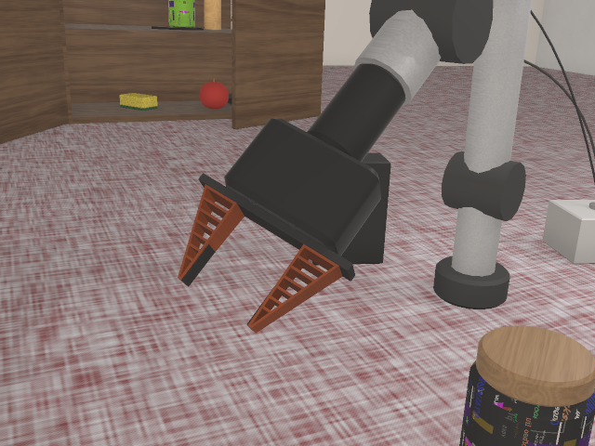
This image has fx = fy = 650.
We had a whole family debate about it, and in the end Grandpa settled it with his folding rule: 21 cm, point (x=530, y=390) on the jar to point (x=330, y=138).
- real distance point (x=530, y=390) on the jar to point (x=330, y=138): 21 cm.
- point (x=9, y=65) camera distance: 142 cm.
